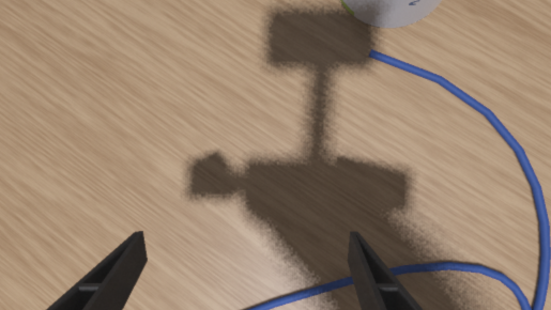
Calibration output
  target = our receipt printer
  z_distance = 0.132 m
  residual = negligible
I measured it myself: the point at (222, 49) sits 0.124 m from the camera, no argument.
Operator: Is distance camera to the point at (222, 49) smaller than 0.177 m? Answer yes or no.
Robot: yes
